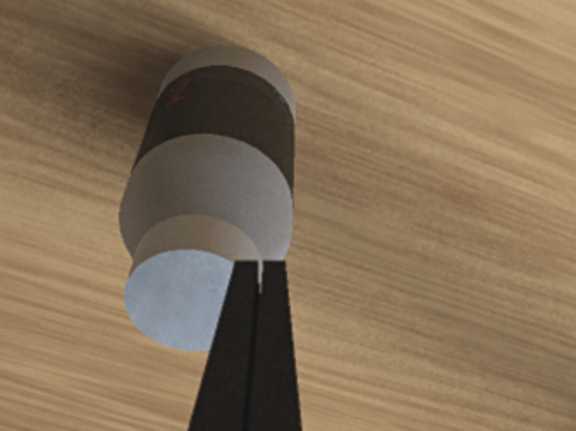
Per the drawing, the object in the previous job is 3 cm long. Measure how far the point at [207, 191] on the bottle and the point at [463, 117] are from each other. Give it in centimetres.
10.6 cm.

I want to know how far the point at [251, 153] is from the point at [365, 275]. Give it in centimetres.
11.1 cm.

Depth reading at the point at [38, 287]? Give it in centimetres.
29.9 cm.

